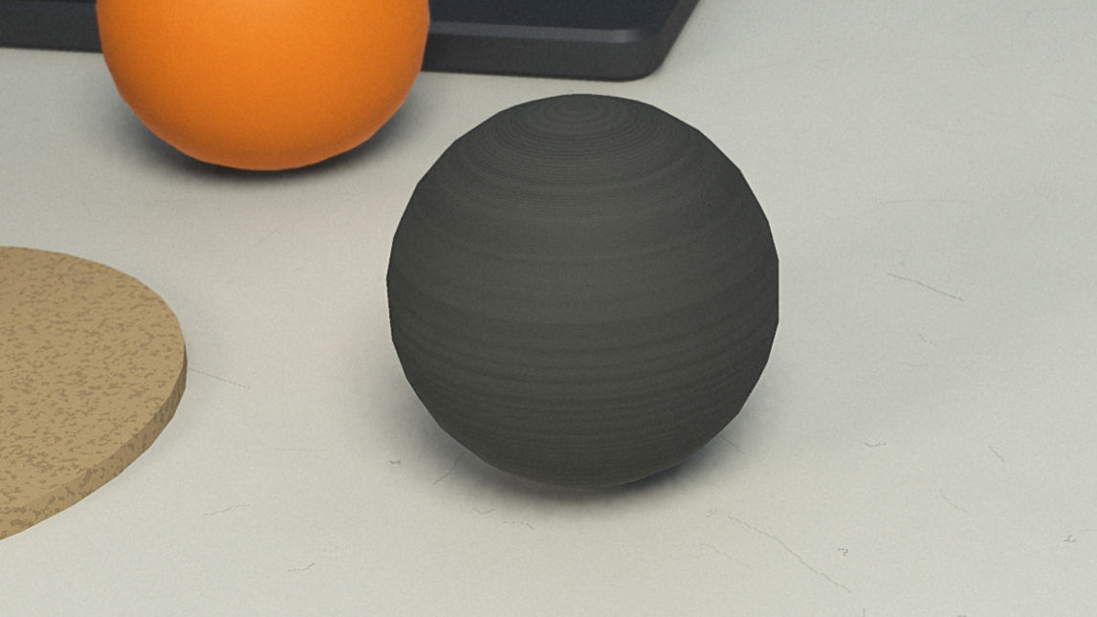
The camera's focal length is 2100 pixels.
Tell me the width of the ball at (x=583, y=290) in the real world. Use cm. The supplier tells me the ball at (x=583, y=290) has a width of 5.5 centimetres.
5.5 centimetres
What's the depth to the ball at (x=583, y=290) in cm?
27.8 centimetres from the camera.
